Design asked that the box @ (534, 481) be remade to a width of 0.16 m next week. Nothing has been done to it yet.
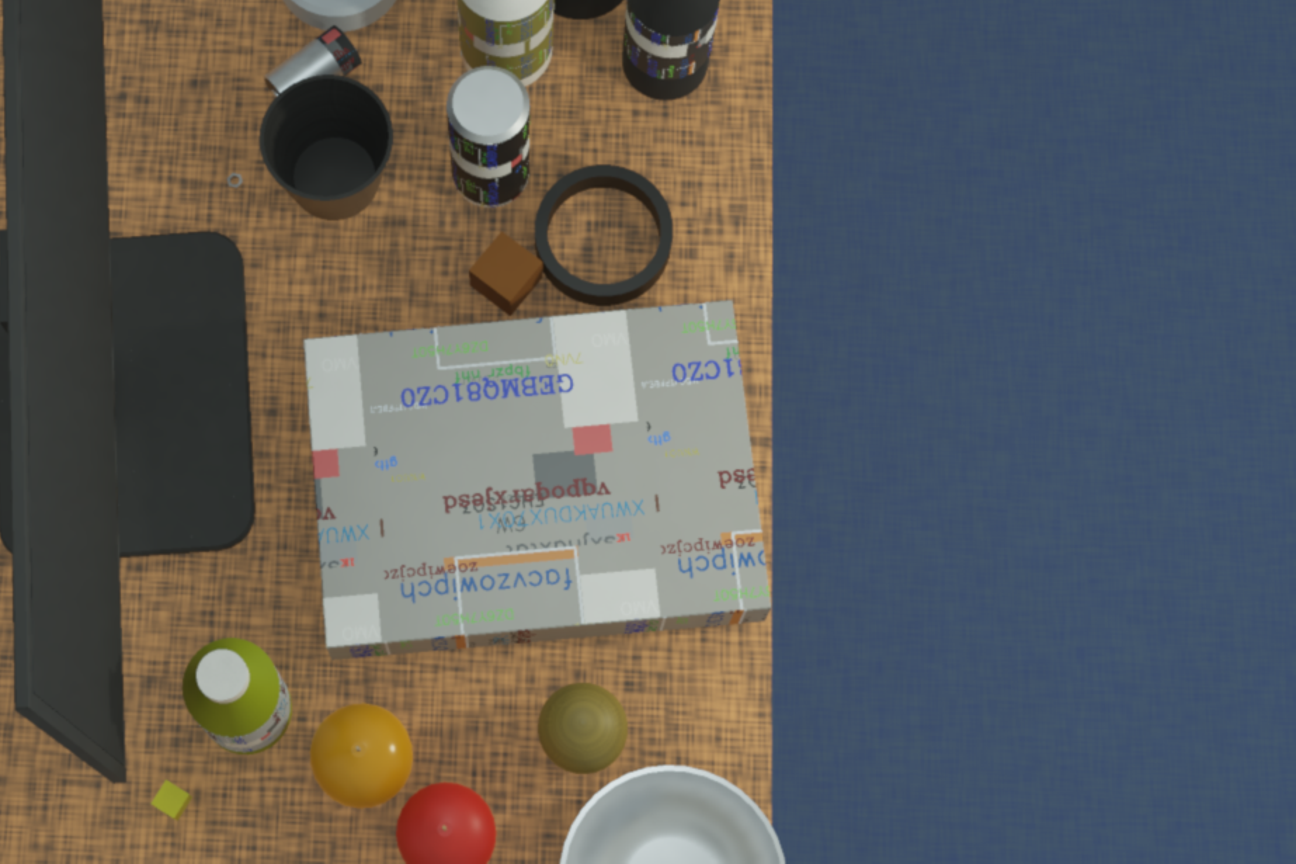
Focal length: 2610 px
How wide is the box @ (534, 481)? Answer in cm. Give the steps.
Distance ≈ 167.0 cm
Edge pixels: (317, 499), (752, 460)
Size in pixels = √((752 - 317)² + (499 - 460)²) = 437 px
Real size = distance × size in pixels / focal length = 167.0 × 437 / 2610 = 28.0 cm
